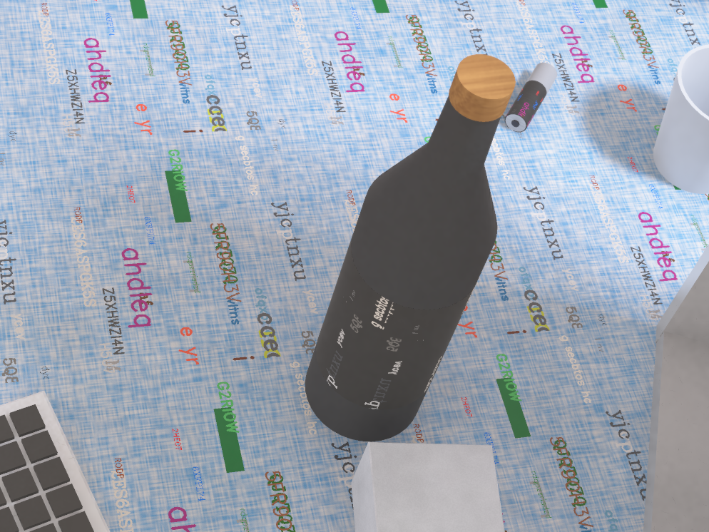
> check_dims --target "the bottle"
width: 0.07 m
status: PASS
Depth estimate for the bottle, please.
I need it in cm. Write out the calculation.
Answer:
Physical span = 7.0 cm (as stated)
Edge pixels: (356, 225), (482, 268)
Apparent span = √((482 - 356)² + (268 - 225)²) = 133 px
Focal length ≈ 1530 px
Distance from the camera = focal length · physical span / apparent span = 1530 · 7.0 / 133 = 80.5 cm
